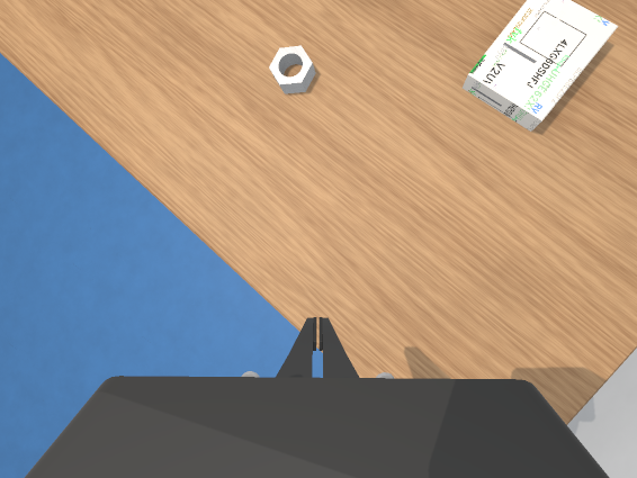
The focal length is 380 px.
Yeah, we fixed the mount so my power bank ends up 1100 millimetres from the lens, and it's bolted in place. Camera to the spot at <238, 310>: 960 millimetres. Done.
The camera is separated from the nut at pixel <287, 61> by 323 millimetres.
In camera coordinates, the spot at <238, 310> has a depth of 960 millimetres.
